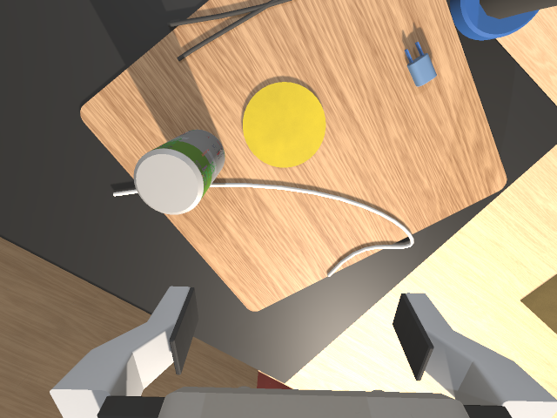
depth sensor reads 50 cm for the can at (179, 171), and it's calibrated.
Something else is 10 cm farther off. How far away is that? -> 60 cm
